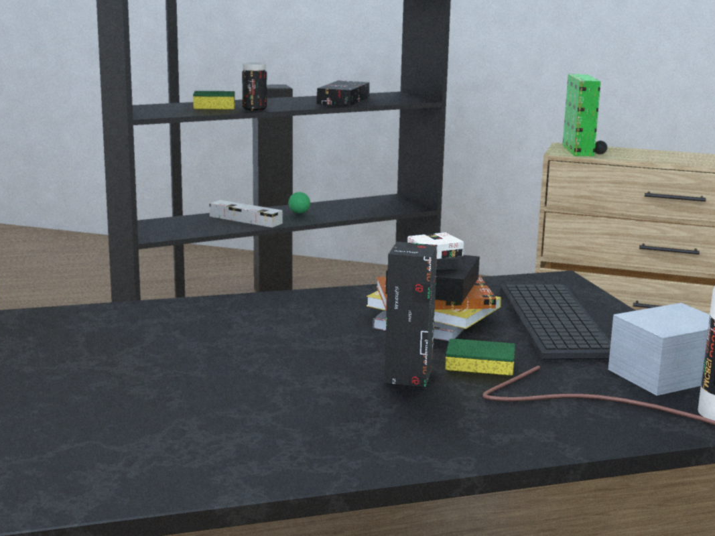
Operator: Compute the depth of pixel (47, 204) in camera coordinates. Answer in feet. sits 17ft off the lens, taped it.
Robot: 17ft.
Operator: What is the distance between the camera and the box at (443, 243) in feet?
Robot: About 6.4ft.
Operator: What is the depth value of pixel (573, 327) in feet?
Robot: About 6.3ft.
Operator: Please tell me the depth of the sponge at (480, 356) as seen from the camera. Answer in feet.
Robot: About 5.7ft.
